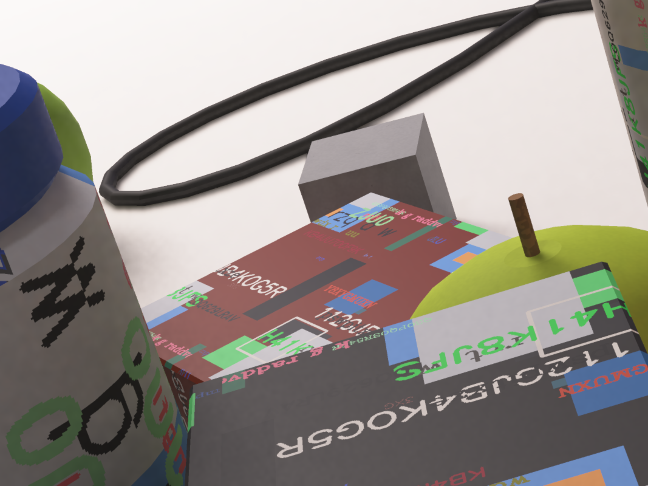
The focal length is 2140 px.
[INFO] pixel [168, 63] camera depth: 30 inches
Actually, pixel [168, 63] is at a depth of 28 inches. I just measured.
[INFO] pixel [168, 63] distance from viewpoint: 28 inches
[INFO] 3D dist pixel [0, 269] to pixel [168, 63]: 17.3 inches
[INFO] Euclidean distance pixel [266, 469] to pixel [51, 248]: 1.8 inches
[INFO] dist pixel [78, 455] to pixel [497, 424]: 2.6 inches
